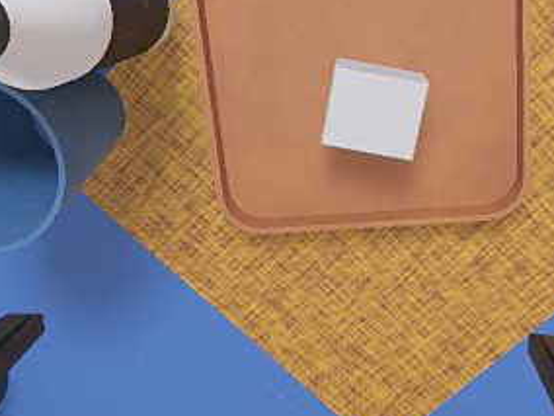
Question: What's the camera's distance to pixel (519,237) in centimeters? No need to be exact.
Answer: 41 centimetres.

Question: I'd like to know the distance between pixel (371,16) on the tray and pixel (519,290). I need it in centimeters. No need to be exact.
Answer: 20 centimetres.

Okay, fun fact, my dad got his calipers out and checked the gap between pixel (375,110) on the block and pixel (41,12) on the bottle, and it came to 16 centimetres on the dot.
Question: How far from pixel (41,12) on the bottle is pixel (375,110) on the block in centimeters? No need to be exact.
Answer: 16 centimetres.

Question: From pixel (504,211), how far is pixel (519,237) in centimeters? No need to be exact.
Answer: 3 centimetres.

